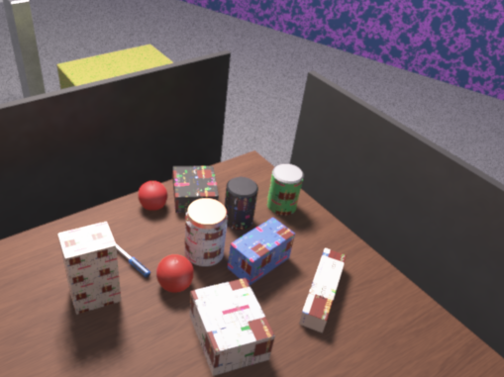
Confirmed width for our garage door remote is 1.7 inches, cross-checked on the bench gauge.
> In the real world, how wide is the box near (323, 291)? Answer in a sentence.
The box near (323, 291) measures 1.8 inches across.
